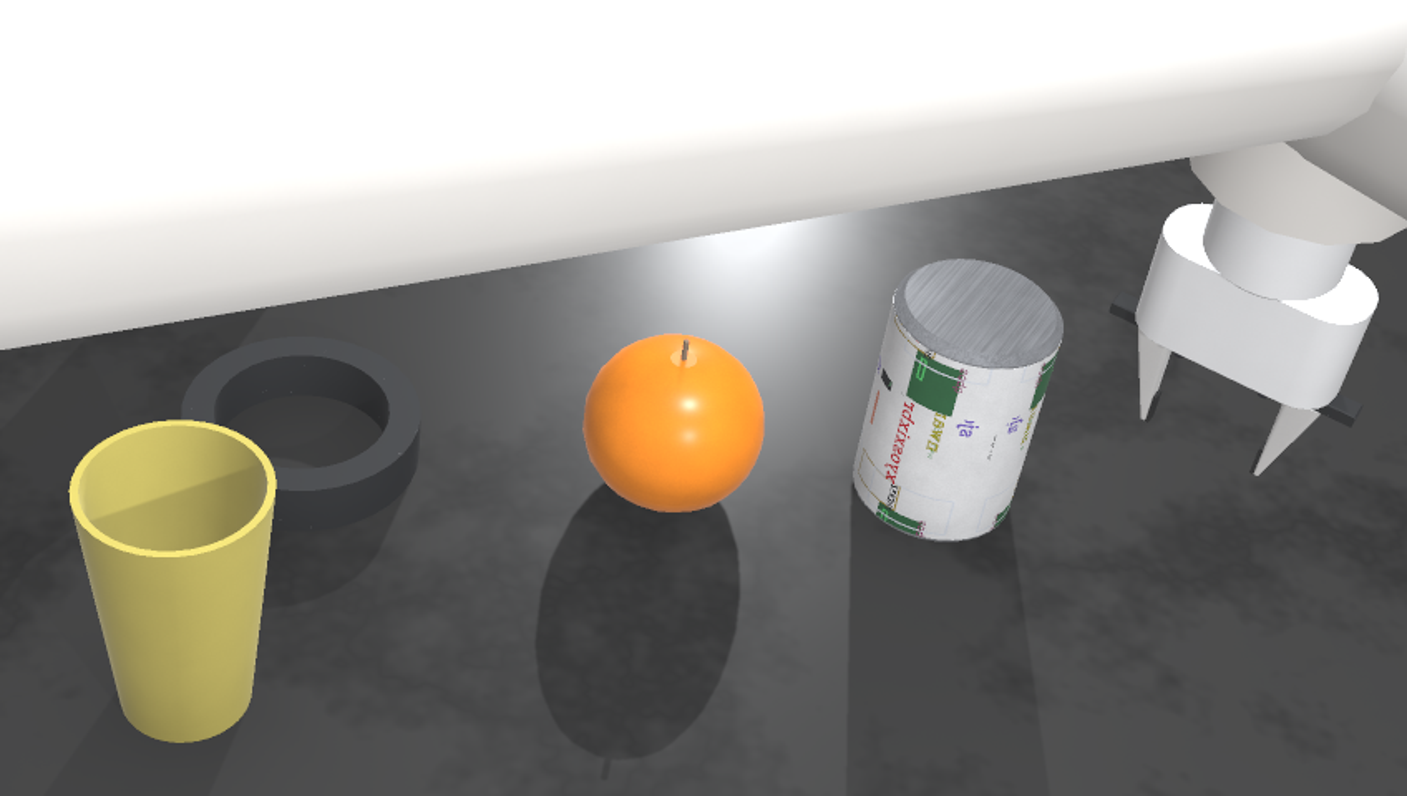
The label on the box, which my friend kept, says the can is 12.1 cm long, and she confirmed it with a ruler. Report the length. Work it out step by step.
Actual size ≈ 12.1 cm (as stated)
So the length is 12.1 cm.
